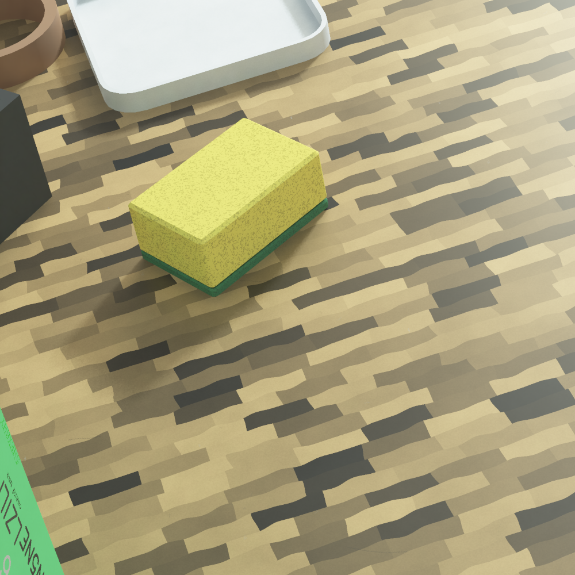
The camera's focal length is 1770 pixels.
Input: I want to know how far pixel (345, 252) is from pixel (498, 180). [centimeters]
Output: 10 centimetres
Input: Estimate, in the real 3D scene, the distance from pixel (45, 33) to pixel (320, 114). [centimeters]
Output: 20.1 centimetres
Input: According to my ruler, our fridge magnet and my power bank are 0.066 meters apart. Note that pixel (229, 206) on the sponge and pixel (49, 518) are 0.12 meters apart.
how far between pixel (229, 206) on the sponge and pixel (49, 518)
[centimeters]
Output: 12 centimetres
